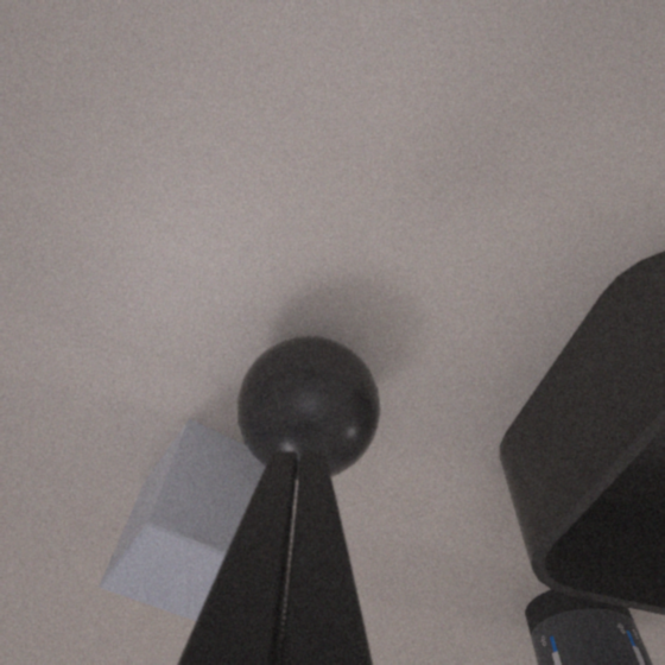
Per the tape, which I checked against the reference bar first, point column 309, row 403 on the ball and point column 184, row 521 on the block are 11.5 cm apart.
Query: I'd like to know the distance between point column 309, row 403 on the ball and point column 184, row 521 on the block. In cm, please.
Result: From point column 309, row 403 on the ball to point column 184, row 521 on the block it is 11.5 cm.
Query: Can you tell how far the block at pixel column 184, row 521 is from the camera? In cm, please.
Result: The scene depth at the block at pixel column 184, row 521 is 28.8 cm.
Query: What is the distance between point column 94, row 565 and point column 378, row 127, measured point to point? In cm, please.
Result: The direct distance between point column 94, row 565 and point column 378, row 127 works out to 44.7 cm.
